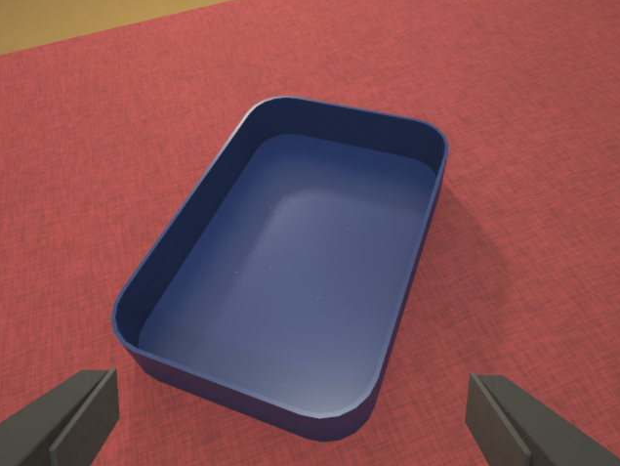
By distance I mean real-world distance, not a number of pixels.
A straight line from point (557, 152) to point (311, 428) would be 27.6 cm long.
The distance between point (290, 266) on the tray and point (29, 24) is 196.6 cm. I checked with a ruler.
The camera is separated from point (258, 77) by 45.6 cm.
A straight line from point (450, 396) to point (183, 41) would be 42.5 cm long.
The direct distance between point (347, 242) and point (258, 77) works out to 21.1 cm.
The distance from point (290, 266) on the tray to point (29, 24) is 196.6 cm.
